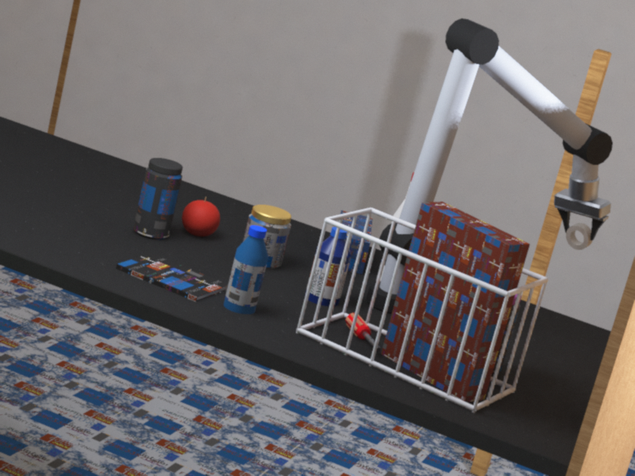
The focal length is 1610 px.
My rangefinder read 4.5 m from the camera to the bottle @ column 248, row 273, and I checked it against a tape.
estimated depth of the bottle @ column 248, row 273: 4.5 m
